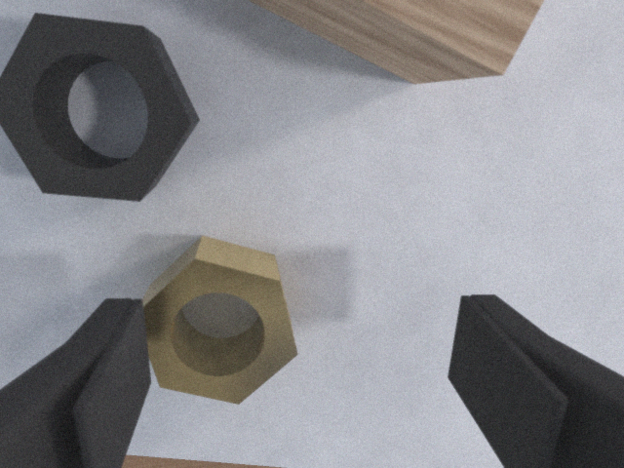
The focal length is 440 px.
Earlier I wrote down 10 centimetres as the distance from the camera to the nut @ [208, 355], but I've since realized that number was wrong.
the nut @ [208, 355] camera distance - 13 centimetres
